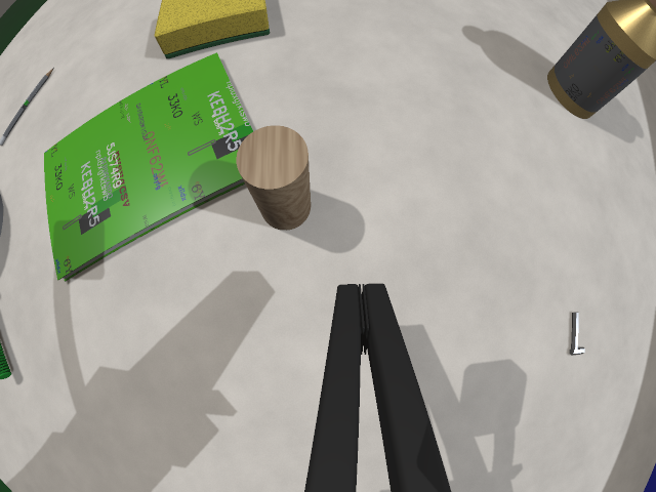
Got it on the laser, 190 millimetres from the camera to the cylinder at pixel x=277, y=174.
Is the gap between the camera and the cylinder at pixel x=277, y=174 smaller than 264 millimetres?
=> Yes
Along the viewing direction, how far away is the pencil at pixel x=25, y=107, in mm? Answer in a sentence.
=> The camera sees the pencil at pixel x=25, y=107 at a depth of 305 millimetres.
